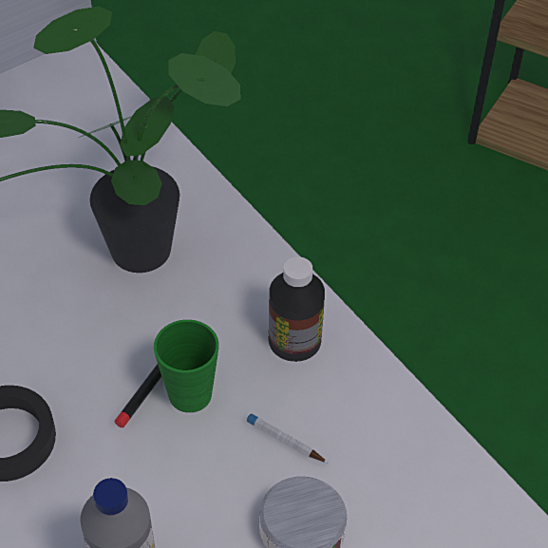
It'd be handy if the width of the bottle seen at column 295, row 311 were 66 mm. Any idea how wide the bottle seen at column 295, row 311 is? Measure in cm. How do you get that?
Distance from the camera: about 121.8 cm
Edges: (269, 309), (323, 309)
Apparent span = 323 - 269 = 54 px
Focal length: about 1150 px
Actual span = distance from the camera * apparent span / focal length = 121.8 * 54 / 1150 = 5.7 cm
